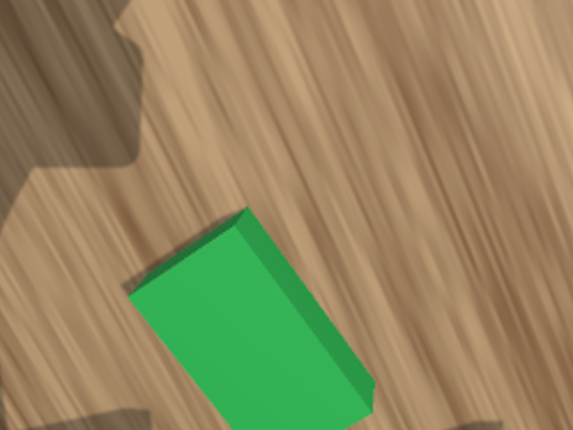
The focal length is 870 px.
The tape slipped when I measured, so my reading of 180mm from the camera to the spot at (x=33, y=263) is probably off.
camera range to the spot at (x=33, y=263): 215mm.
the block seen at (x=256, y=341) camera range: 194mm.
